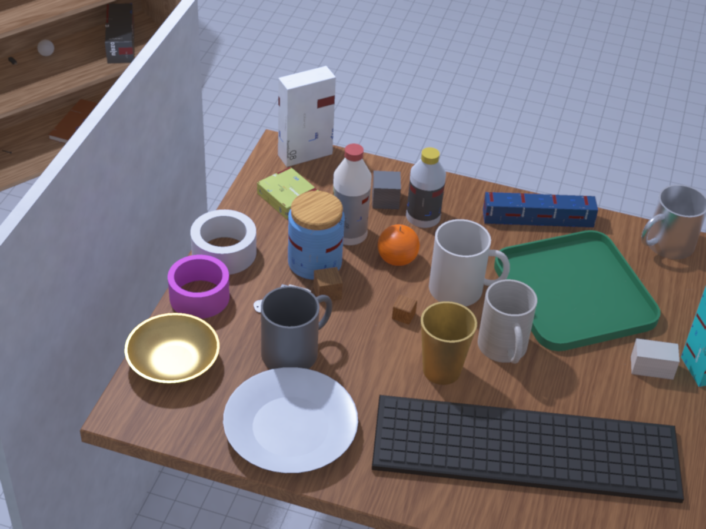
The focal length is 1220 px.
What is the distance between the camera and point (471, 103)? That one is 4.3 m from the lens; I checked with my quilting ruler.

4.3 m

